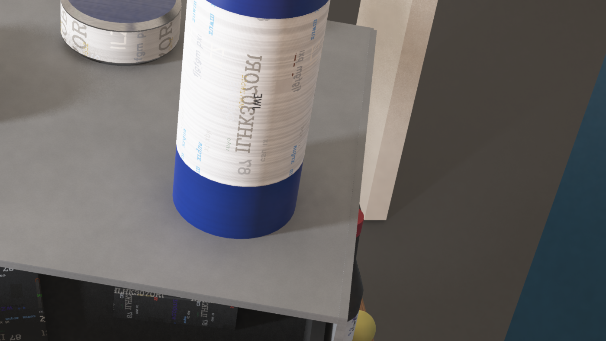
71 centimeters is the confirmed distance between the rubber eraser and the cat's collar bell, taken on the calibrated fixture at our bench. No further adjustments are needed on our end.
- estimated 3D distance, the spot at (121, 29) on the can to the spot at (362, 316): 55 centimeters.
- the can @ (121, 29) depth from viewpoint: 75 centimeters.
